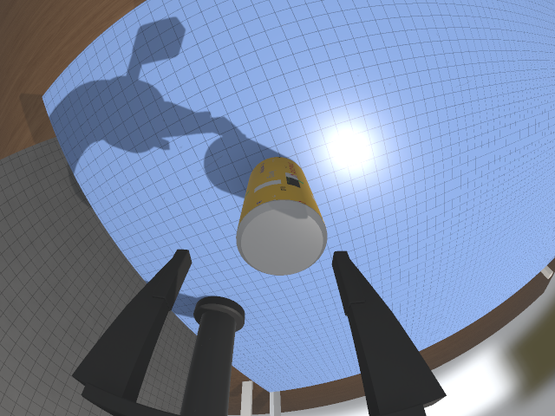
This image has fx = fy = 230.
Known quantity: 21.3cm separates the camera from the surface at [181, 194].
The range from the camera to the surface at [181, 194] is 21.3cm.
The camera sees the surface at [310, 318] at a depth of 30.4cm.
